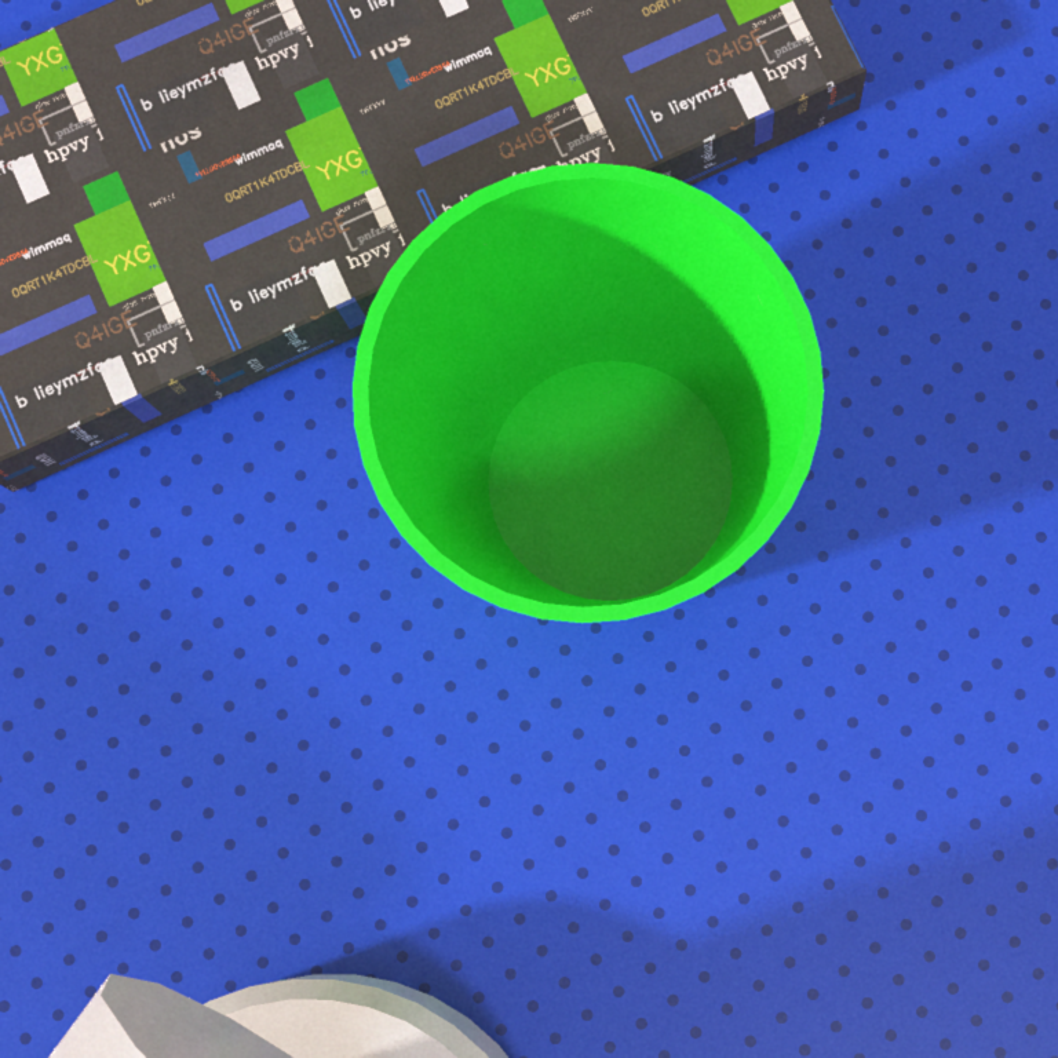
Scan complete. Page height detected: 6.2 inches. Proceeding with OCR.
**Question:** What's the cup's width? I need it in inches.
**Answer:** 3.5 inches, roughly.

